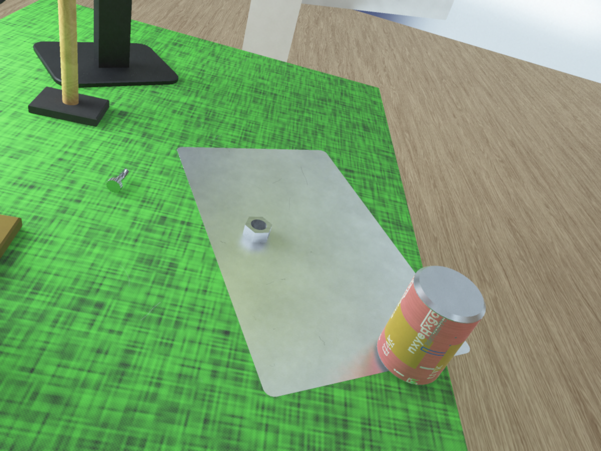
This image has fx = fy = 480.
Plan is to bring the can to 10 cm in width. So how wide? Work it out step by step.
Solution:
Depth ≈ 47.0 cm
Opposite edges: (399, 302), (459, 348)
Size in the image = √((459 − 399)² + (348 − 302)²) = 76 px
True size = depth × size in the image / focal length = 47.0 × 76 / 480 = 7.4 cm
